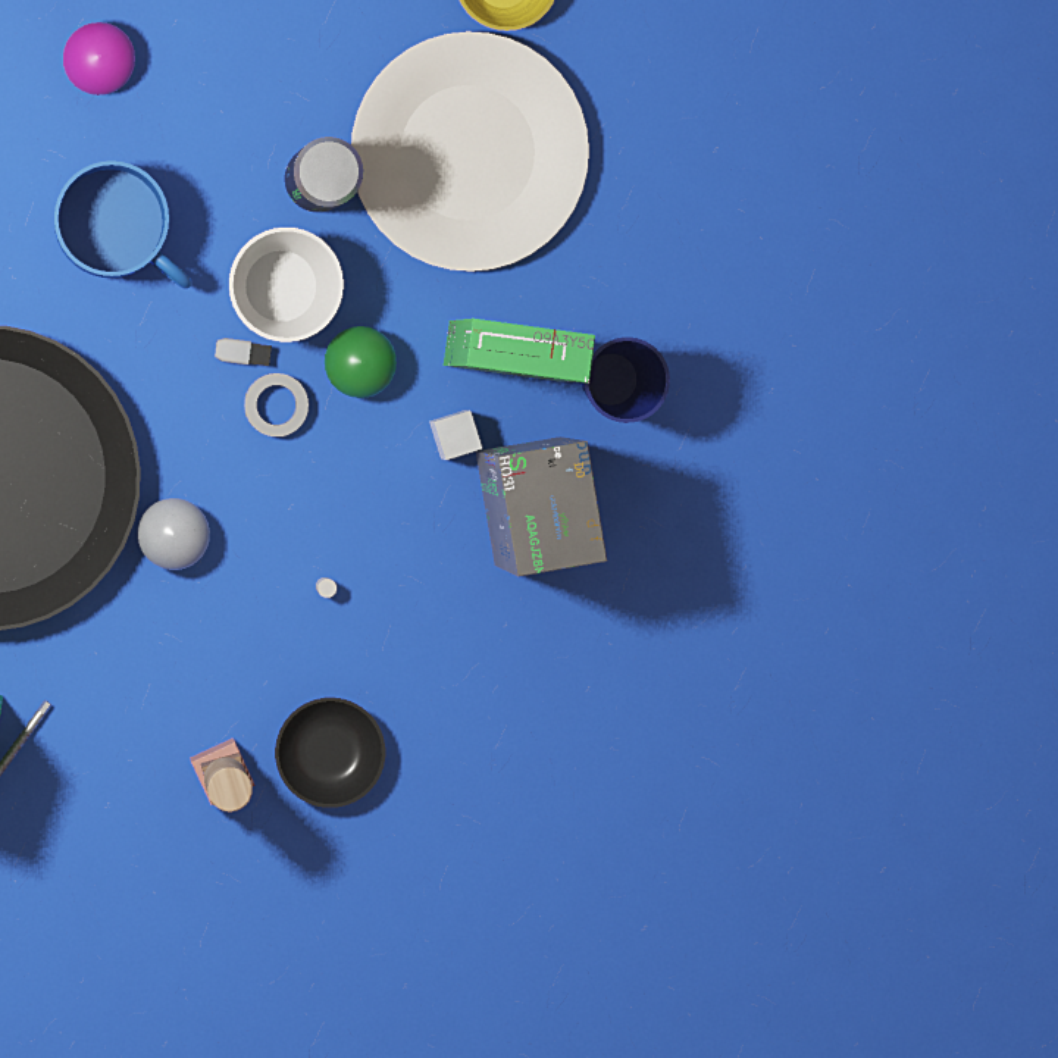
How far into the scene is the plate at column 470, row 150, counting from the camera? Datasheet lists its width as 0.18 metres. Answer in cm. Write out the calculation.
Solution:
Physical span ≈ 18.0 cm, as given
Endpoints: (364, 166), (586, 134)
Span in the image = √((586 − 364)² + (166 − 134)²) = 224 px
Focal length ≈ 4060 px
Depth = focal length × physical span ÷ span in the image = 4060 × 18.0 ÷ 224 = 326.2 cm
